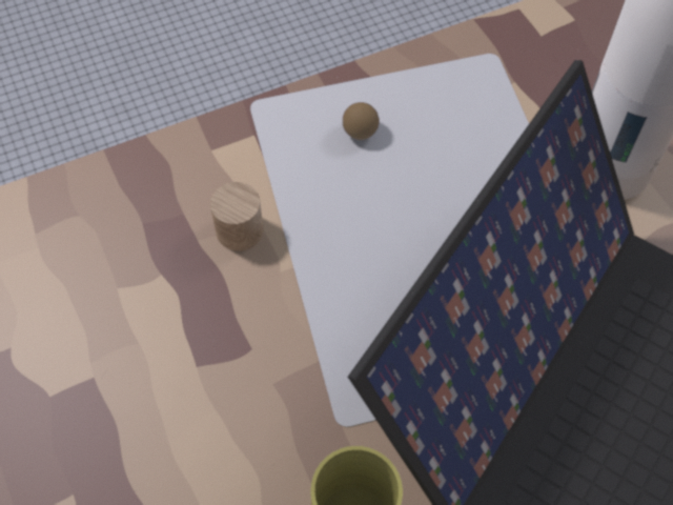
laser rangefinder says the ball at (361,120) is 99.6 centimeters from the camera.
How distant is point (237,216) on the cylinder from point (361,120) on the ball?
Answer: Straight line: 17.6 centimeters.
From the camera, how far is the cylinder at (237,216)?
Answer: 91.9 centimeters.
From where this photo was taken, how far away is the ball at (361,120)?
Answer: Using the given value, 99.6 centimeters.
